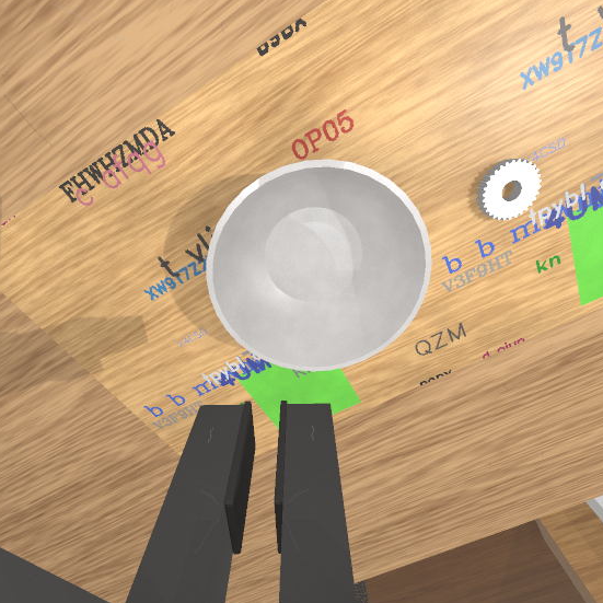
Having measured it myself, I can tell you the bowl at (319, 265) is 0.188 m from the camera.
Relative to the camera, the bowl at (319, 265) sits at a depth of 0.188 m.
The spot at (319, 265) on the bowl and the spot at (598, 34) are 0.167 m apart.
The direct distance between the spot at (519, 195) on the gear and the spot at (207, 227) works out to 0.17 m.
